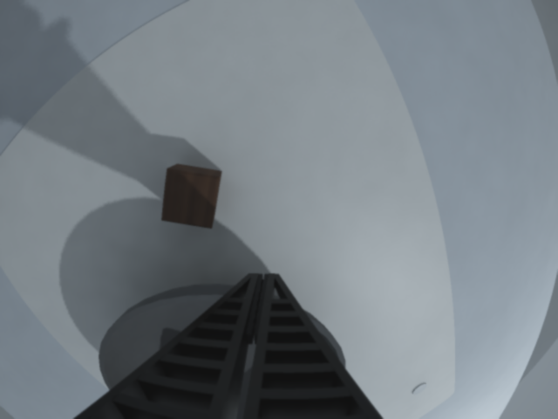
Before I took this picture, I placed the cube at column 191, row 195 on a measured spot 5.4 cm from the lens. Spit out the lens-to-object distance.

5.4 cm

